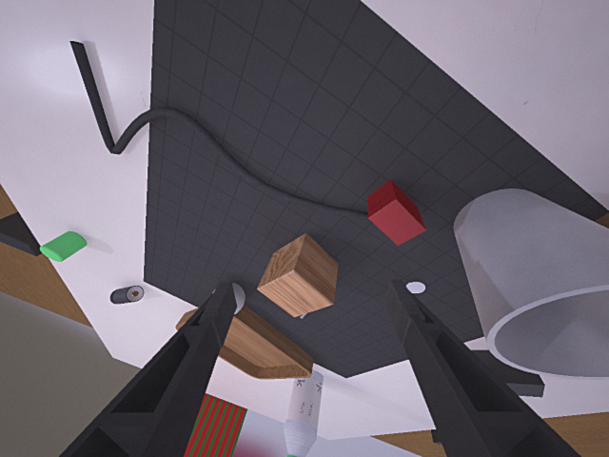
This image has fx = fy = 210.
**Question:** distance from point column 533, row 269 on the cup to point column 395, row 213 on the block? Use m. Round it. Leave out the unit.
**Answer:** 0.07

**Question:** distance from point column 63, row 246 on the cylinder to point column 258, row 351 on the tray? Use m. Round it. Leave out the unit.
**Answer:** 0.34

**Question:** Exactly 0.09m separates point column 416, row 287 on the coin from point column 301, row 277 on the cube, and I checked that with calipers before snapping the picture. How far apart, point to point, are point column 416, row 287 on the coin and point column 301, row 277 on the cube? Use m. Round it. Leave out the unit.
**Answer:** 0.09

